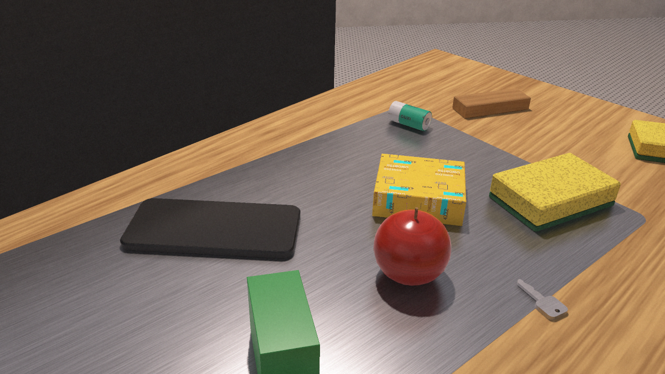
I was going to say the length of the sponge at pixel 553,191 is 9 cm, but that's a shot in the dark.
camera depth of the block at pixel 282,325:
39 cm
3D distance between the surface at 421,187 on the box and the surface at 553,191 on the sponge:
13.1 cm
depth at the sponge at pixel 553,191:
58.6 cm
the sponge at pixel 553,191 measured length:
11.7 cm
